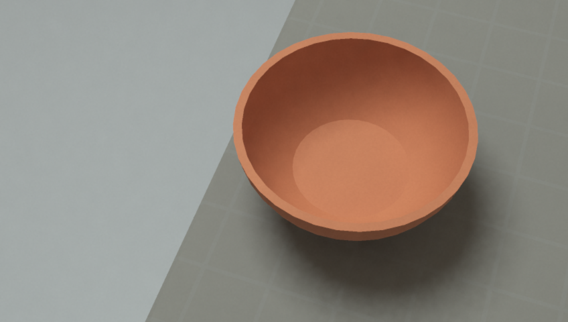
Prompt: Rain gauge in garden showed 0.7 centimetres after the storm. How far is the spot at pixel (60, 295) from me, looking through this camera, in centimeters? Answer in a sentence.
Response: The spot at pixel (60, 295) sits 126.6cm from the camera.

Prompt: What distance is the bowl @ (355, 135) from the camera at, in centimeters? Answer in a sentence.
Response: Measured from the camera, the bowl @ (355, 135) is 31.3cm away.

